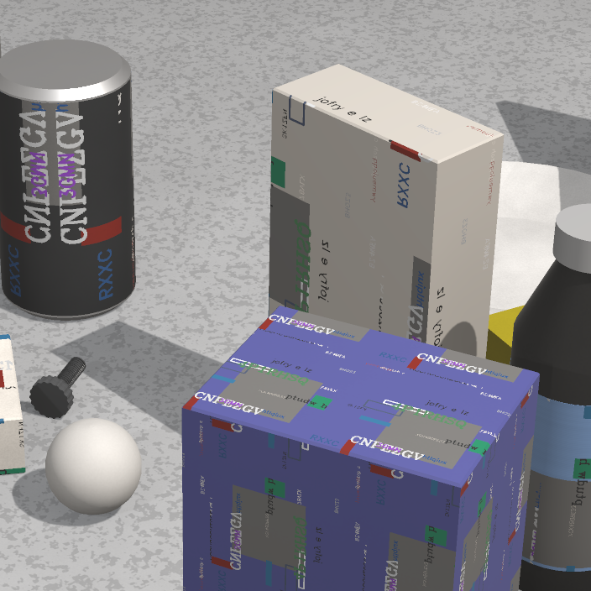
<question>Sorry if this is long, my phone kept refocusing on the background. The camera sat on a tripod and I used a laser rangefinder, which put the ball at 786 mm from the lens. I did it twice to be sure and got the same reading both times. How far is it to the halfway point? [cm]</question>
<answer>39.3 cm.</answer>
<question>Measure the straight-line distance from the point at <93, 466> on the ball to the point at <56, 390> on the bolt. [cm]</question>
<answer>Approximately 8.3 cm.</answer>
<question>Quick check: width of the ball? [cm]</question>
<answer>Approximately 3.8 cm.</answer>
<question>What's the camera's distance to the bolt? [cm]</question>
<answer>Approximately 86.2 cm.</answer>
